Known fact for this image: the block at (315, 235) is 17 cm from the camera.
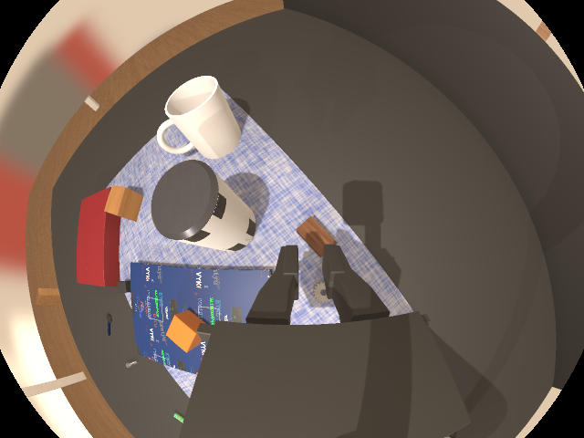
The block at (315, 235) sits 17 cm from the camera.
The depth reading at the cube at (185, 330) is 13.5 cm.
